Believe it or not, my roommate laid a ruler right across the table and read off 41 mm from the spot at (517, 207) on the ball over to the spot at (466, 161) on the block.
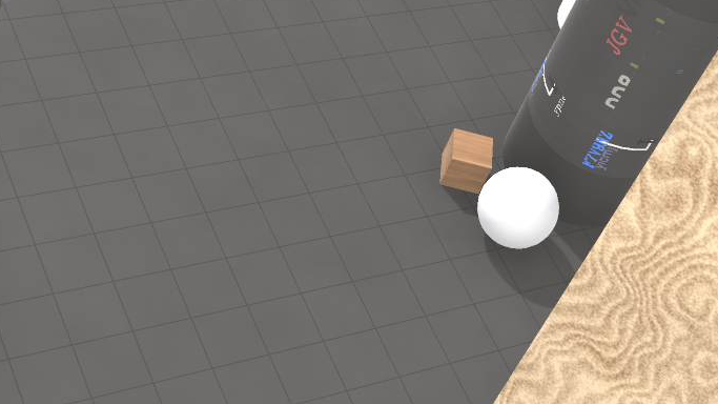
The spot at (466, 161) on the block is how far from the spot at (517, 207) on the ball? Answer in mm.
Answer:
41 mm
